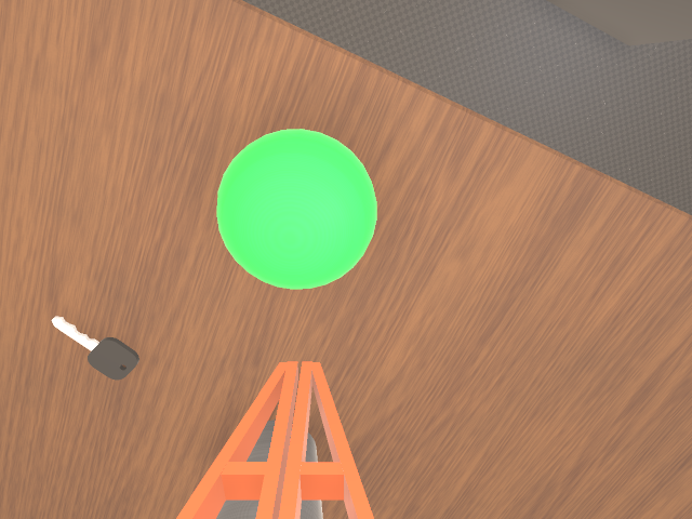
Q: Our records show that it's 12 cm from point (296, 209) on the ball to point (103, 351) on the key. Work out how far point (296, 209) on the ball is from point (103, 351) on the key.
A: 12 cm
